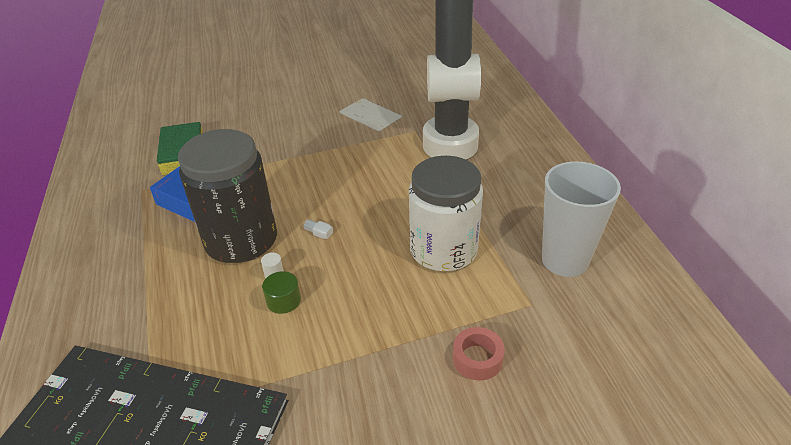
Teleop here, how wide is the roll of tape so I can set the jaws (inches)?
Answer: 1.9 inches
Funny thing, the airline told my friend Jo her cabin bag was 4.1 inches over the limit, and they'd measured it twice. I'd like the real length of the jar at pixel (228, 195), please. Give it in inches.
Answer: 5.9 inches
